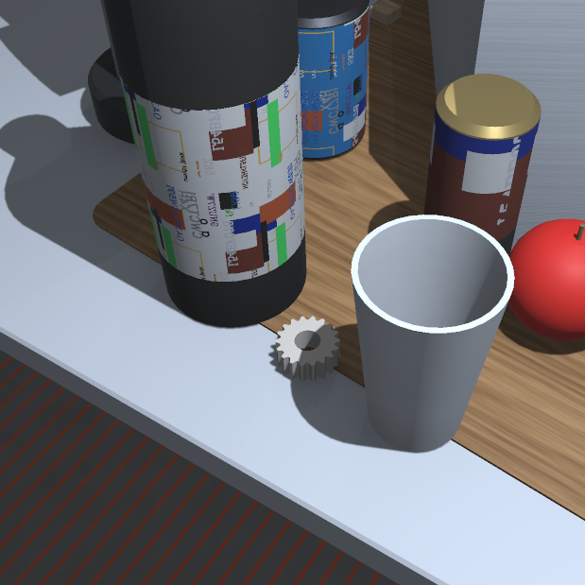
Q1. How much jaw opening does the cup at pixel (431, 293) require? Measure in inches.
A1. 2.6

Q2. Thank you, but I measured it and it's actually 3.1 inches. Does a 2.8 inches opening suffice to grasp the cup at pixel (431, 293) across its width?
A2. no

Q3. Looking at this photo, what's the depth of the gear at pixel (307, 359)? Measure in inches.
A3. 22.3

